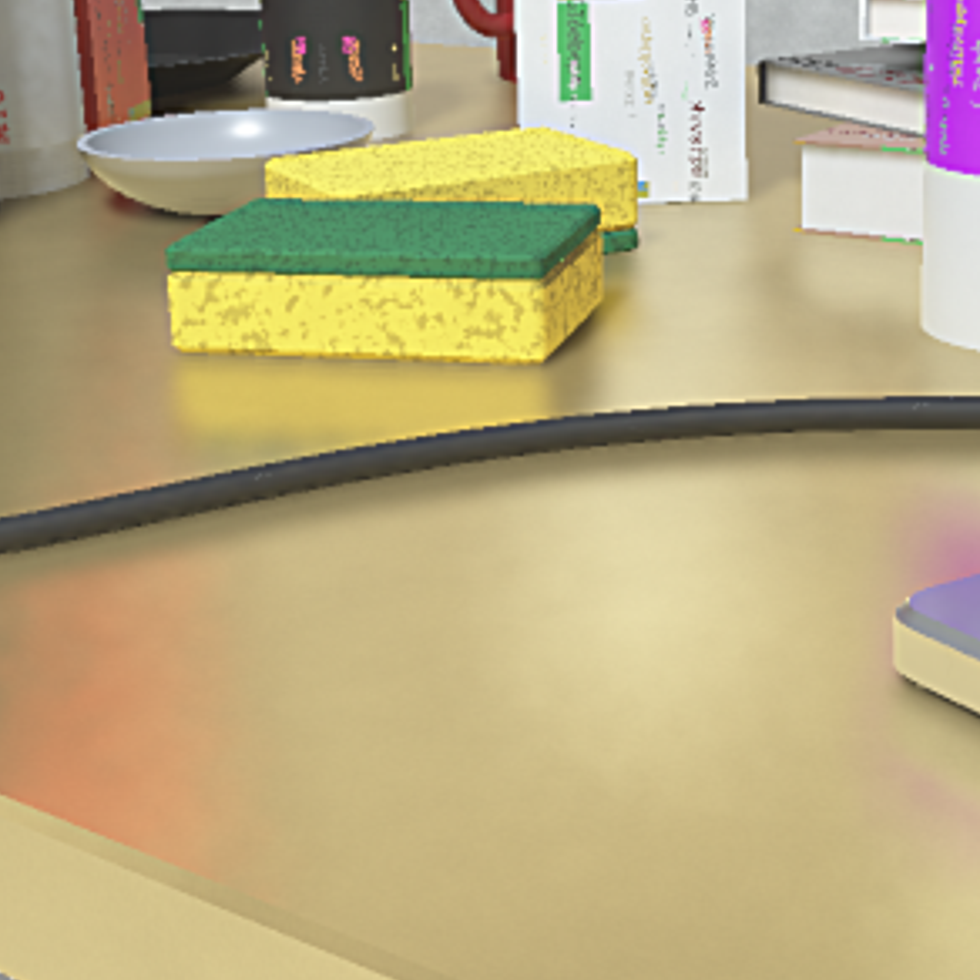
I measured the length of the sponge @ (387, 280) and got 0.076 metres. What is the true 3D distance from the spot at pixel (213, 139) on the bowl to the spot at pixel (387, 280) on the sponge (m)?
approx. 0.182 metres
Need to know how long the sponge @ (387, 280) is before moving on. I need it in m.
0.076 metres
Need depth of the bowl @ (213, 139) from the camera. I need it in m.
approx. 0.554 metres
